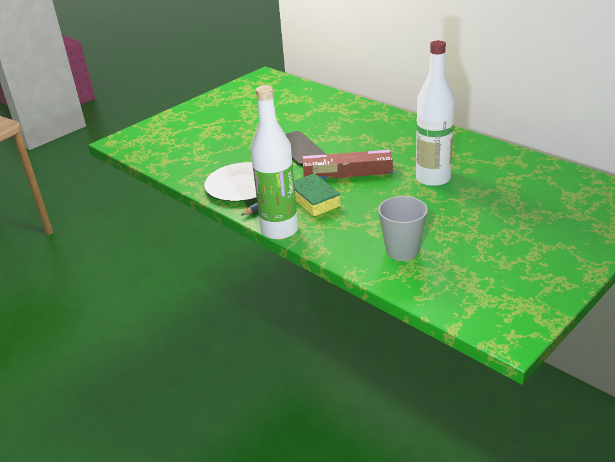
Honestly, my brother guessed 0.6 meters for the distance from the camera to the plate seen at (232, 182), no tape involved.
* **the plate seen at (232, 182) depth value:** 1.6 meters
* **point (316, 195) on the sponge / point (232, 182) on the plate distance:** 0.2 meters
